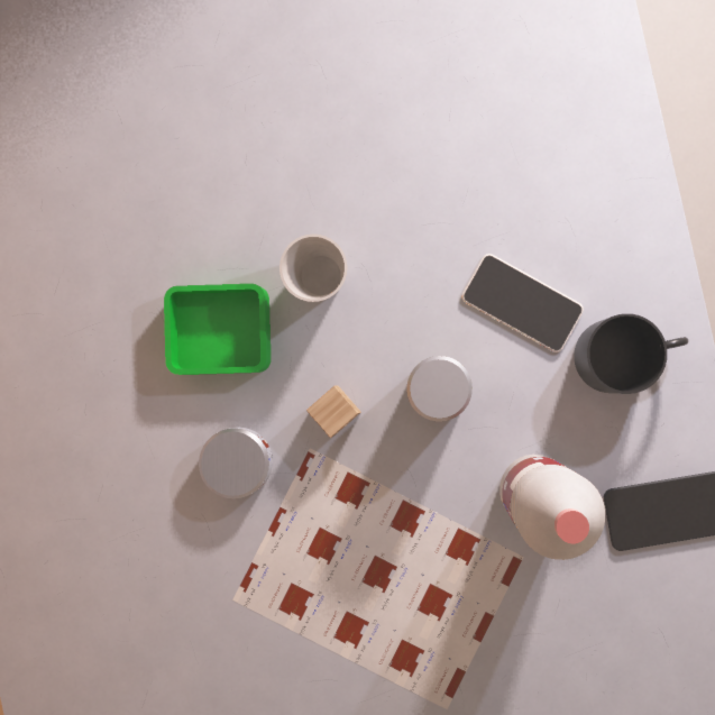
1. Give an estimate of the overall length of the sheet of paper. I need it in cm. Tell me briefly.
It's about 29.5 cm long.
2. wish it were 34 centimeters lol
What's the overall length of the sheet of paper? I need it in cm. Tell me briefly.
I'd say 29.5 cm.
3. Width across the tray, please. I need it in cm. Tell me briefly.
Around 12.7 cm across.
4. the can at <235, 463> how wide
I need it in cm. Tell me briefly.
Roughly 8.7 cm.
